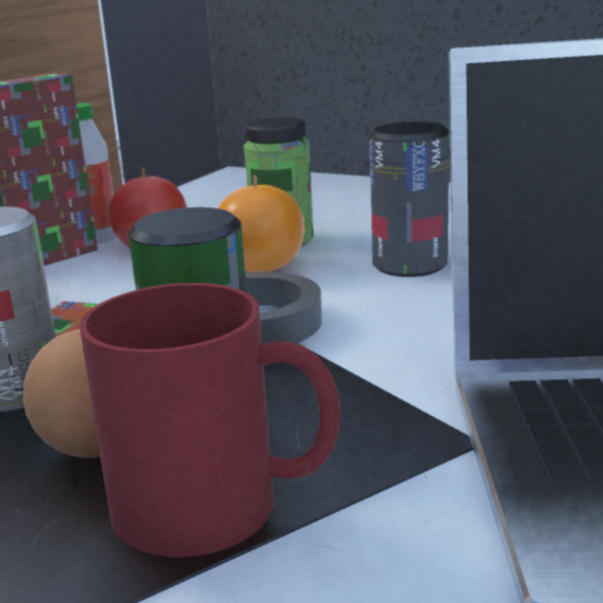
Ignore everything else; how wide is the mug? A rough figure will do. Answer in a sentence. Edge to edge, the mug spans 0.11m.
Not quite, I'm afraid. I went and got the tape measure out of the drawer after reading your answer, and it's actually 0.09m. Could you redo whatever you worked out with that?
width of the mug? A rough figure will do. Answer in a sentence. Edge to edge, the mug spans 0.09m.
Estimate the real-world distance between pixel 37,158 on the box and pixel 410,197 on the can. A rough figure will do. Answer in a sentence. The direct distance between pixel 37,158 on the box and pixel 410,197 on the can works out to 0.28m.
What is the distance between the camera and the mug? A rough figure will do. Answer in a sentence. The camera sees the mug at a depth of 0.31m.
